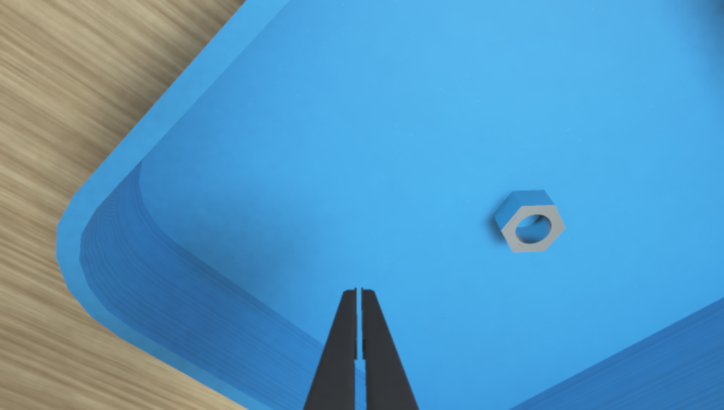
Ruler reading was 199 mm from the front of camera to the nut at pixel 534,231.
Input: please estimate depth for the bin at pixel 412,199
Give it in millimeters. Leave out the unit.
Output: 195
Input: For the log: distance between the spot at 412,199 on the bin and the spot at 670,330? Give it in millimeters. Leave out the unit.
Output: 158
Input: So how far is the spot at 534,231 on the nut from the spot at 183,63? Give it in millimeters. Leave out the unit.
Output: 153
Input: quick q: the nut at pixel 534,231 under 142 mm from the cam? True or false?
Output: False.
